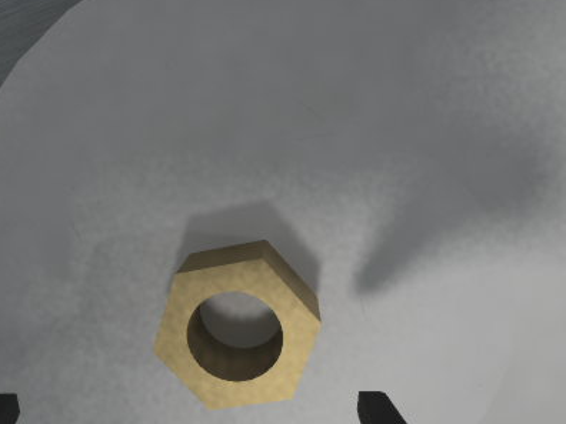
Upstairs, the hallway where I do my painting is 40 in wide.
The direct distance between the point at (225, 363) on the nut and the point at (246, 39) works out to 3.4 in.
